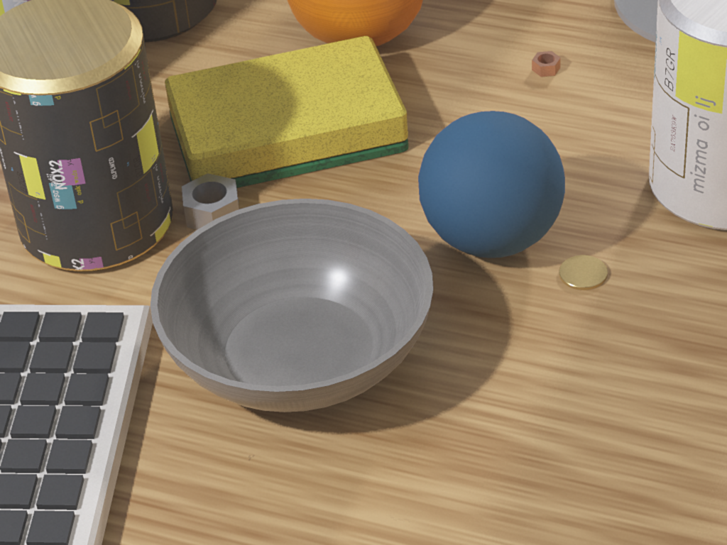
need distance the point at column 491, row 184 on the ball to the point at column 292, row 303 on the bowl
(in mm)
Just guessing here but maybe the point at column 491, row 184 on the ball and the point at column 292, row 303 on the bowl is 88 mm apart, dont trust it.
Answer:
105
